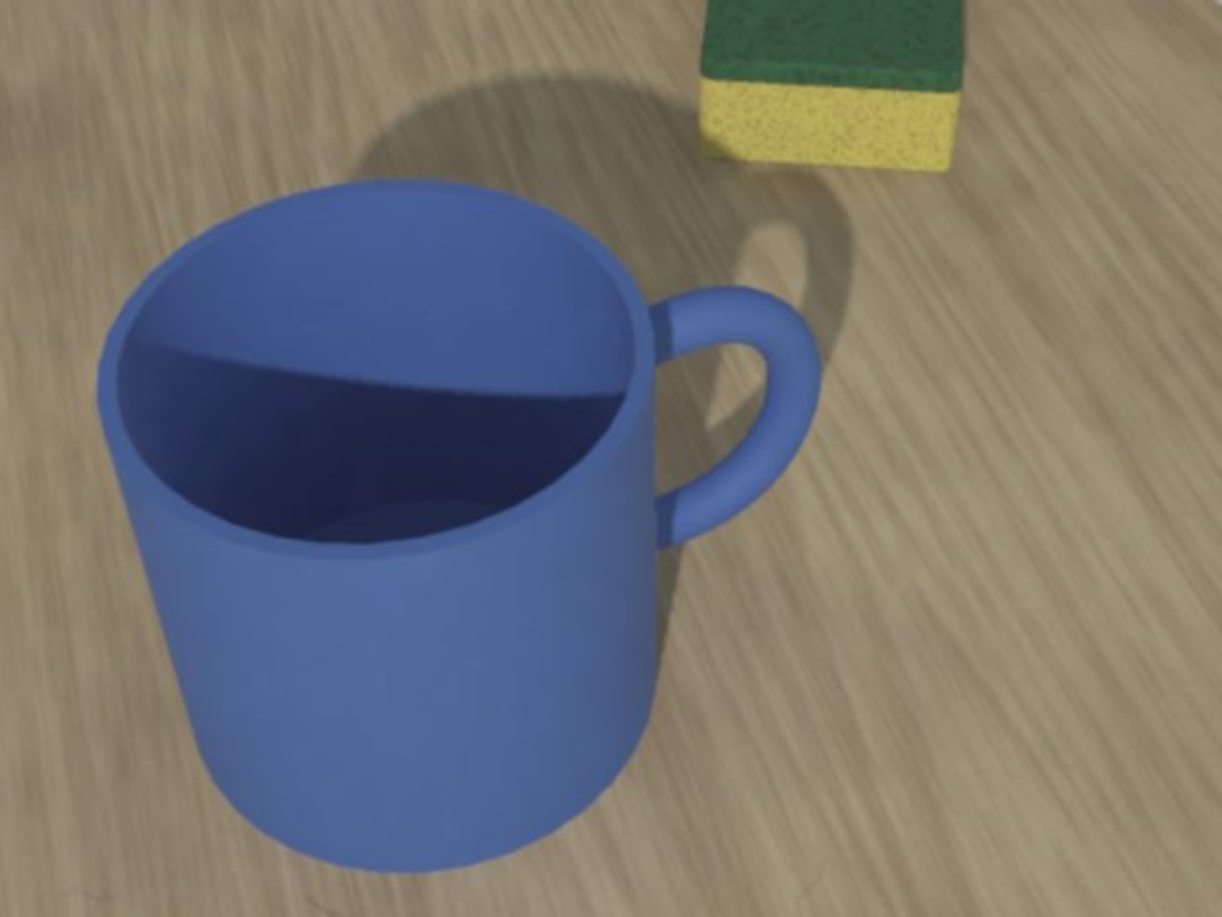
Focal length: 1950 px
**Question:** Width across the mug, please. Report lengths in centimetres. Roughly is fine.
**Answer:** 10cm

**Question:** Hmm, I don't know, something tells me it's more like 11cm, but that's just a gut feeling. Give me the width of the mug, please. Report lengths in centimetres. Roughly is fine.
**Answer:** 10cm

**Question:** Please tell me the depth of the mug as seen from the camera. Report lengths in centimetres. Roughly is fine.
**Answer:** 37cm

